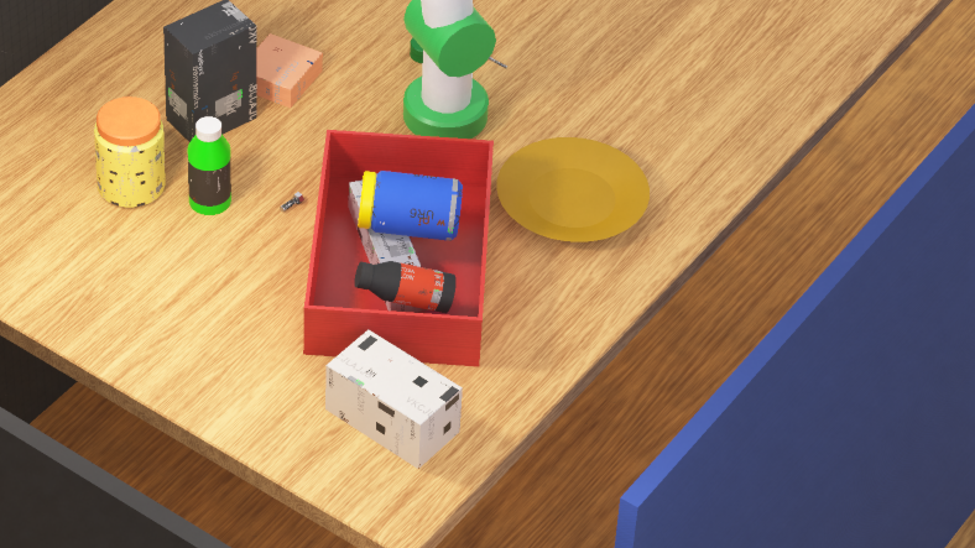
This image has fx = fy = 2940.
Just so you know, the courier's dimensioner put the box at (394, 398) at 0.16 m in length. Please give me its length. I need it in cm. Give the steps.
Actual span = 16.0 cm (as stated)
No estimate is needed, so the answer is 16.0 cm.
